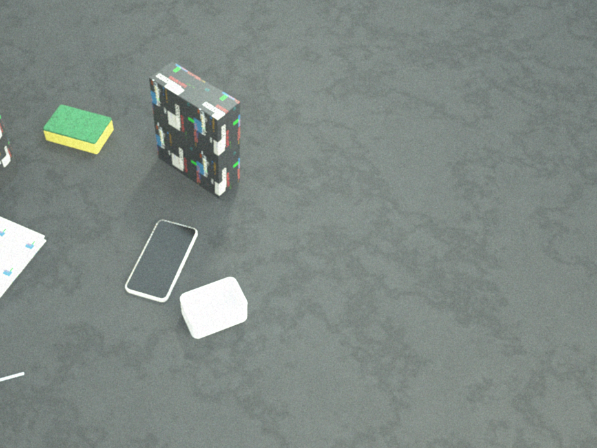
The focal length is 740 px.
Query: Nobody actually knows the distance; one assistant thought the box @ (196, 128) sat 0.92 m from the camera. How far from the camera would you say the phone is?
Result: roughly 1.25 m
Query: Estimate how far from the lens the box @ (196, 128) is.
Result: roughly 1.25 m
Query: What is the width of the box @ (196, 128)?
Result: roughly 0.18 m
